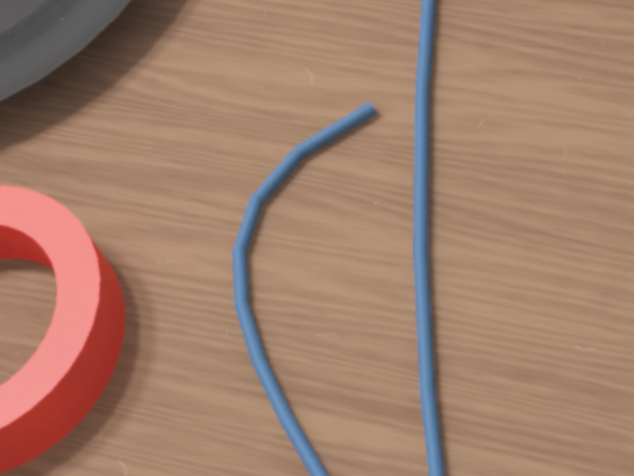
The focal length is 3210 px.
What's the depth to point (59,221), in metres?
1.138
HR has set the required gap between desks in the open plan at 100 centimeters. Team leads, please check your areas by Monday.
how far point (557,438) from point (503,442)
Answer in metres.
0.018
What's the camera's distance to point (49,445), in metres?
1.115
